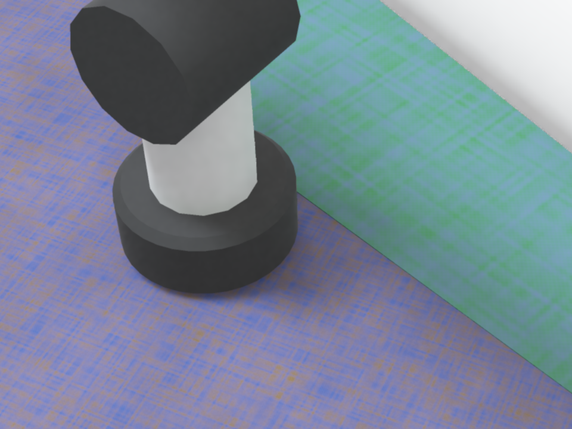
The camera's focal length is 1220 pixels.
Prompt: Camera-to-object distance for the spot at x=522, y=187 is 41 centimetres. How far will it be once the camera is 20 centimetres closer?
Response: Going by the figure you gave, it's 21 centimetres.

